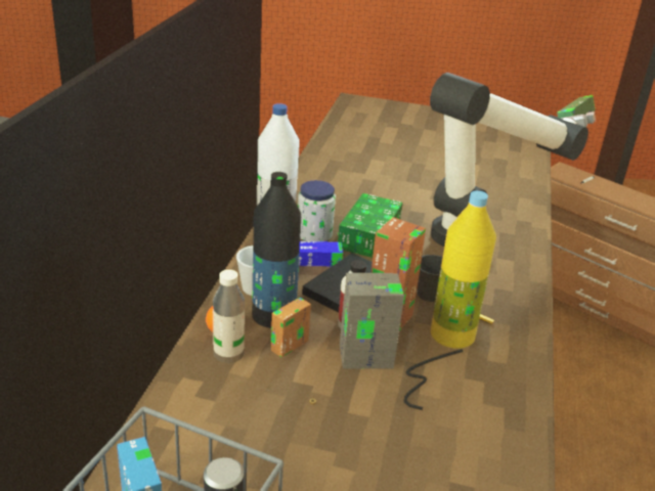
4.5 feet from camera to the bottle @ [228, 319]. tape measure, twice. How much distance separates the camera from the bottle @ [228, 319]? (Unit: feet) 4.5
